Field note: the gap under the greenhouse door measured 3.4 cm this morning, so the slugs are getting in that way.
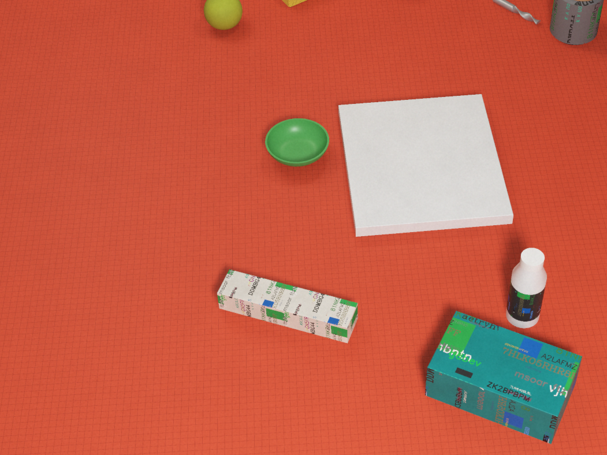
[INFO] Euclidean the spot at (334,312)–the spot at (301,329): 6 cm
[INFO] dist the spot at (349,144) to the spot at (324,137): 4 cm
